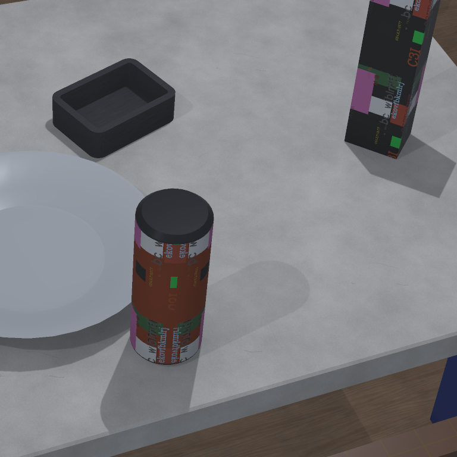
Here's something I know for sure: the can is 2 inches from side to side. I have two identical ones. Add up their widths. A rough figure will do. 4 inches
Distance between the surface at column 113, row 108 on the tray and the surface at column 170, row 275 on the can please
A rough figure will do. around 12 inches
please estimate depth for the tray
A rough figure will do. around 47 inches
